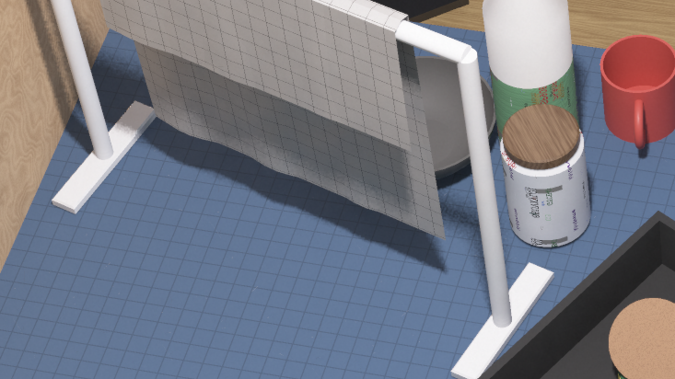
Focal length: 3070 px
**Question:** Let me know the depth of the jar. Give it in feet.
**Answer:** approx. 10.3 feet

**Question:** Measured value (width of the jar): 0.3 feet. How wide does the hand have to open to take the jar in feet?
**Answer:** 0.3 feet

